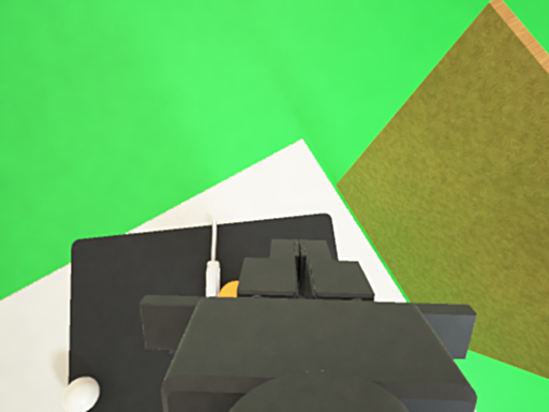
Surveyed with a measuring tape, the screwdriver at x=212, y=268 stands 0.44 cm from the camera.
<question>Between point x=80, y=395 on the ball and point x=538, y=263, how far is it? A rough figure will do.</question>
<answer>About 0.78 meters</answer>
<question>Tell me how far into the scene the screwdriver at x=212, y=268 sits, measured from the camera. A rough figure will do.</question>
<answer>It looks closer to 0.44 meters, so I'd double-check that 0.44 cm.</answer>
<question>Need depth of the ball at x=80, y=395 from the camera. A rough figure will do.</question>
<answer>About 0.38 meters</answer>
